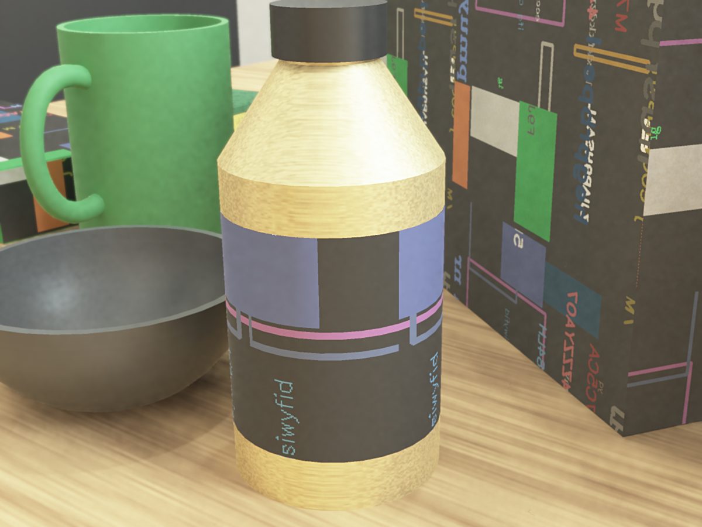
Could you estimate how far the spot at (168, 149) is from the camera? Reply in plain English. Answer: Its depth is about 17.2 in.
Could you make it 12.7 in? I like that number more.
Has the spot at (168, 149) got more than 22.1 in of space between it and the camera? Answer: No
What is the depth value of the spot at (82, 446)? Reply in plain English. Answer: Depth: 11.6 in.
